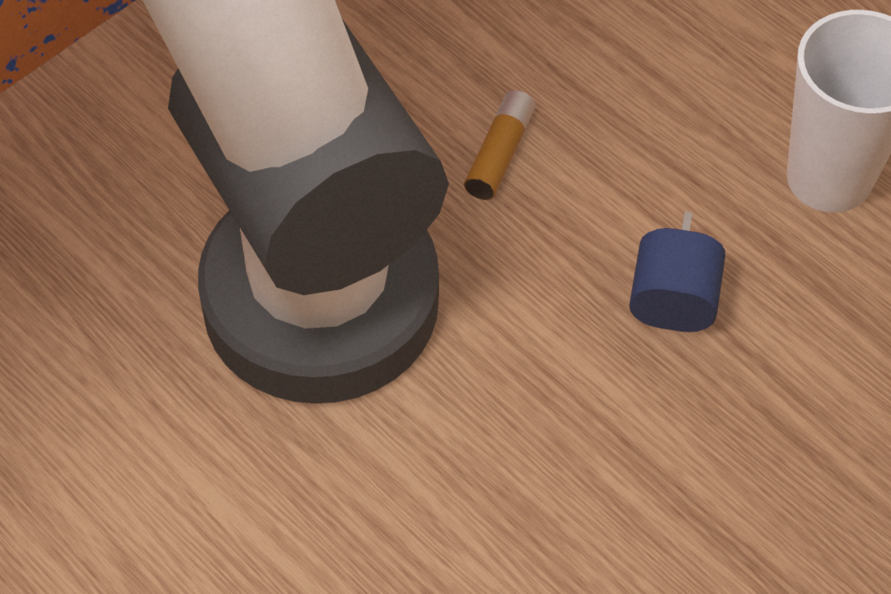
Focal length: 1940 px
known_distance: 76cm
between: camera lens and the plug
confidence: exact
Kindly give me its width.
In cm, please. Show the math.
Depth = 76.0 cm (your figure)
Opposite edges: (636, 263), (721, 277)
Span in pixels = √((721 - 636)² + (277 - 263)²) = 86 px
Physical span = depth · span in pixels / focal length = 76.0 · 86 / 1940 = 3.4 cm
